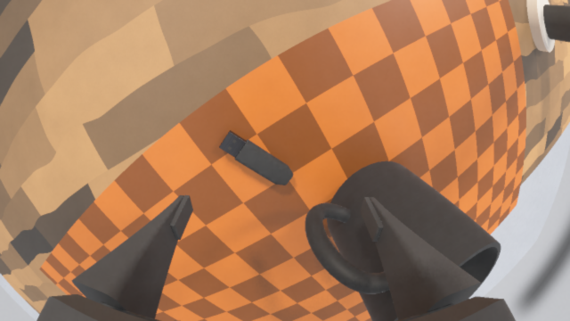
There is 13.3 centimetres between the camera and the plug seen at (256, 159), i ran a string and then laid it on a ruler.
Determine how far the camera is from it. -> 13.3 centimetres.
